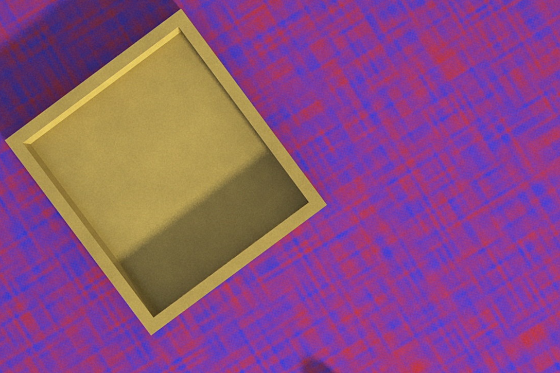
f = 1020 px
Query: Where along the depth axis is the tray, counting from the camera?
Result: Approx. 19 in
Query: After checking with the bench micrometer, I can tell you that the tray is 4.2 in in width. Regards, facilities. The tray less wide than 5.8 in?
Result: Yes
